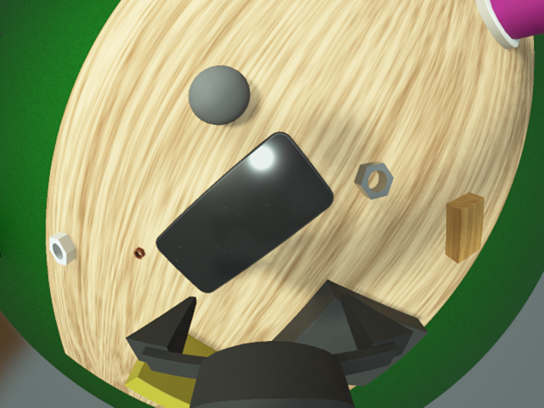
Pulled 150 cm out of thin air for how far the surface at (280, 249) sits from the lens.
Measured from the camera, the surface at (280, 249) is 17.6 cm away.
